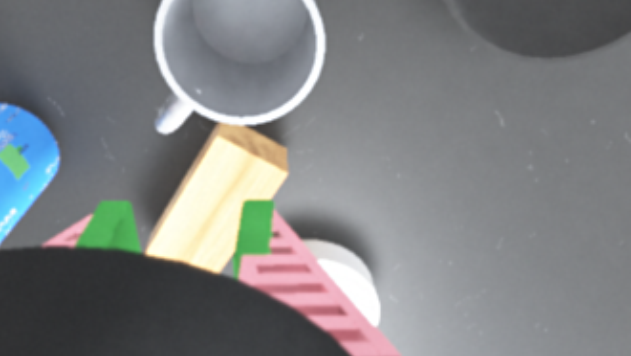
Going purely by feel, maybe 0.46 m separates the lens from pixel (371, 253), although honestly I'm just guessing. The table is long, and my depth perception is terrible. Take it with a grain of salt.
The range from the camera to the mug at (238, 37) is 0.31 m.
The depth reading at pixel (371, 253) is 0.41 m.
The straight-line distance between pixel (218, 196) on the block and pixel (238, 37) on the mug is 0.1 m.
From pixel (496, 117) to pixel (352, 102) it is 0.1 m.
